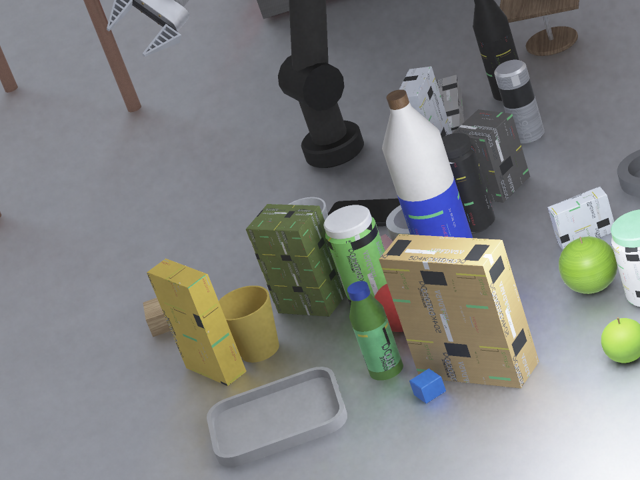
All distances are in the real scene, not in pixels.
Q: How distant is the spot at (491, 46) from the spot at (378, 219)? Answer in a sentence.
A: It comes to 0.4 m.
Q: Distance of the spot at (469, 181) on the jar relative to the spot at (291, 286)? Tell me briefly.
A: Around 0.3 m.
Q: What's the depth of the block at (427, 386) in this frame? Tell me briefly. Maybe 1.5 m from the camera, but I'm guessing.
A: Around 2.8 m.
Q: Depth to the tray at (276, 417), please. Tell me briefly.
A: 2.8 m from the camera.
